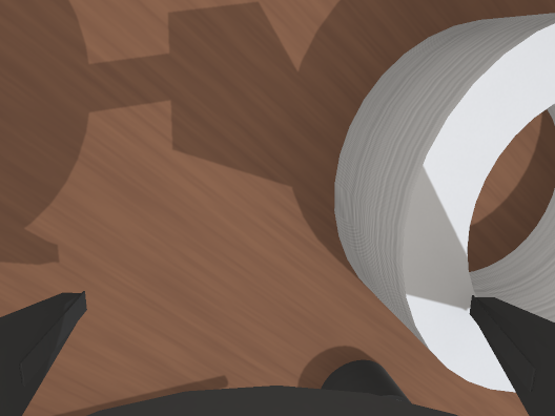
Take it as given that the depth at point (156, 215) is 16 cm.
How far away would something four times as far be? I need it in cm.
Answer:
64 cm
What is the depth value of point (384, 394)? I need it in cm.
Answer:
17.9 cm
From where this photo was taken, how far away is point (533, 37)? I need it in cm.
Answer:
12.2 cm
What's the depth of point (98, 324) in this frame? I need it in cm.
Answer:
16.6 cm
